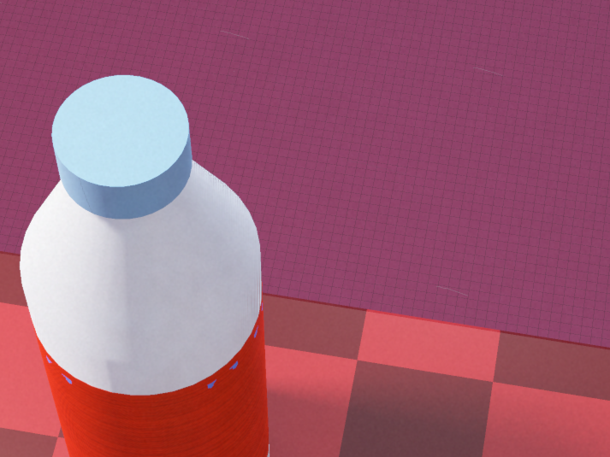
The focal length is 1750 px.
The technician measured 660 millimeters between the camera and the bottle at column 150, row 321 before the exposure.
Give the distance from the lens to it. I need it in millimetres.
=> 660 millimeters
